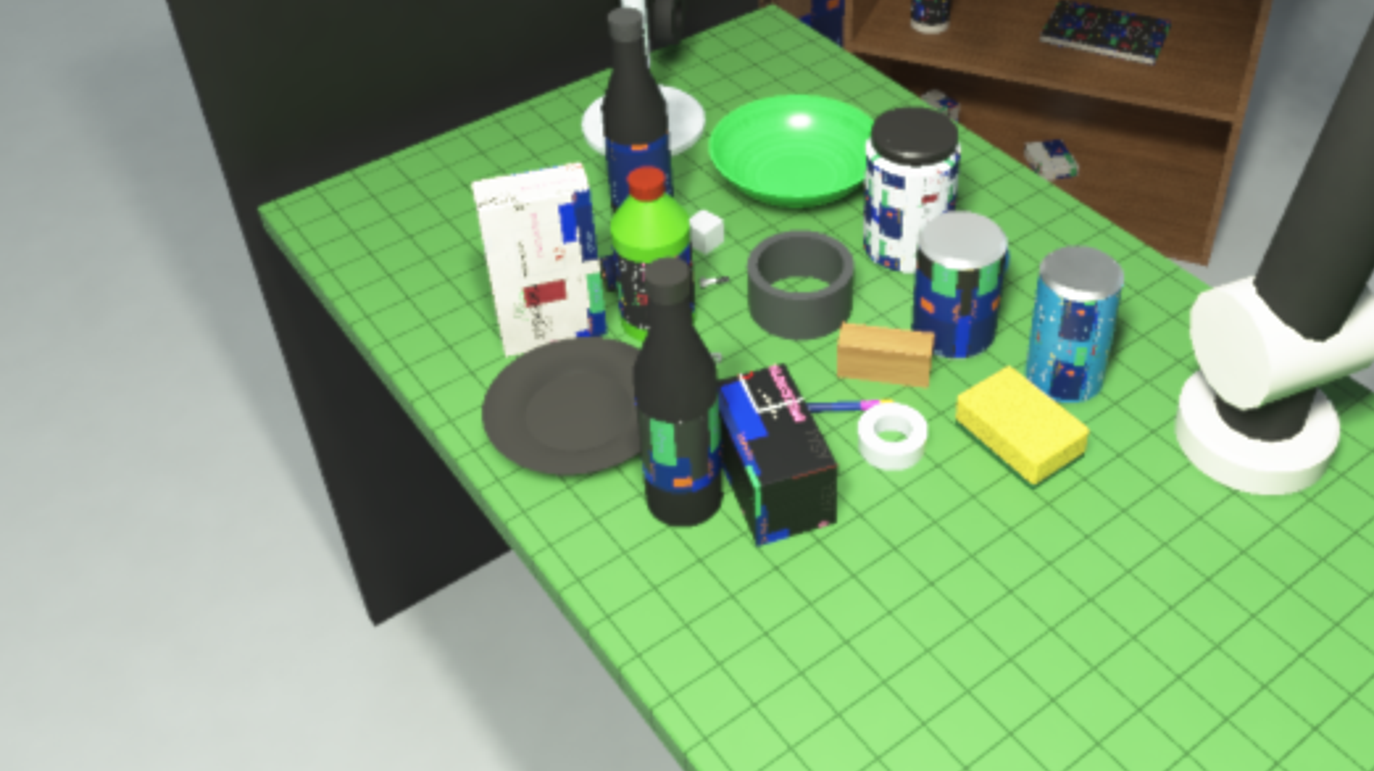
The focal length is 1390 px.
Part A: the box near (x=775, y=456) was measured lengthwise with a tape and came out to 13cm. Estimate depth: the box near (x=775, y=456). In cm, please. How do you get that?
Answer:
Physical size = 13.0 cm (given)
Endpoints: (742, 373), (805, 530)
Apparent size = √((805 − 742)² + (530 − 373)²) = 169 px
Distance from the camera = focal length × physical size ÷ apparent size = 1390 × 13.0 ÷ 169 = 106.9 cm
